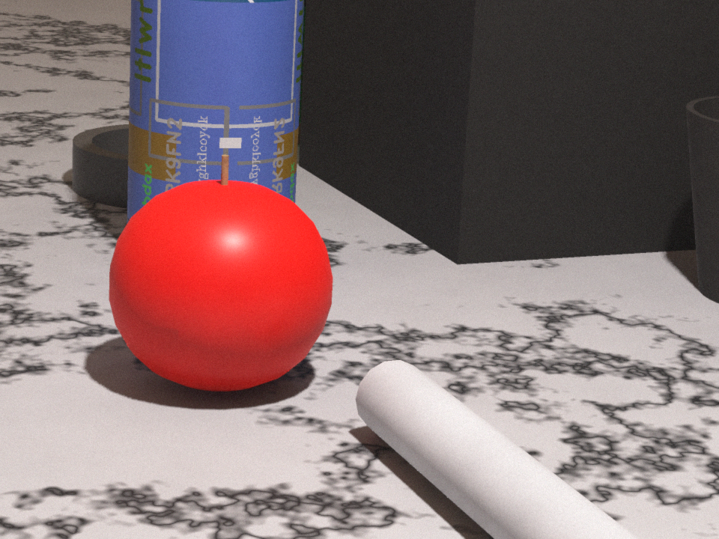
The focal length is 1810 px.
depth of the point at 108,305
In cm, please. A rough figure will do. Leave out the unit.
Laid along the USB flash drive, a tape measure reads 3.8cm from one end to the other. 72
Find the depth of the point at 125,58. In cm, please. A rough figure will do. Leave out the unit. 129
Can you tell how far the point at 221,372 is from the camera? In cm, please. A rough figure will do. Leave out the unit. 61
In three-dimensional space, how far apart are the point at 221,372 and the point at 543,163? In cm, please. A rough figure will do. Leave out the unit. 25
